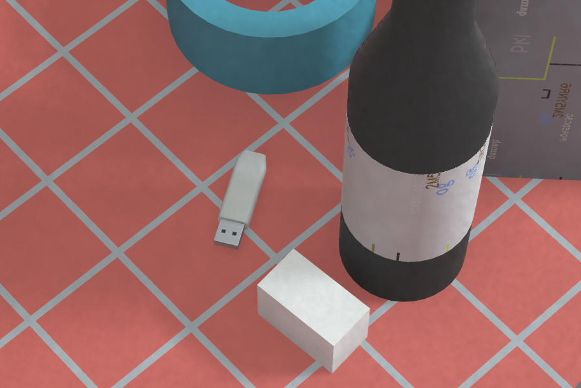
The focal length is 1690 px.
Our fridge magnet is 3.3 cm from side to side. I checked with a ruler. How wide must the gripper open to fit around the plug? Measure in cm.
1.5 cm

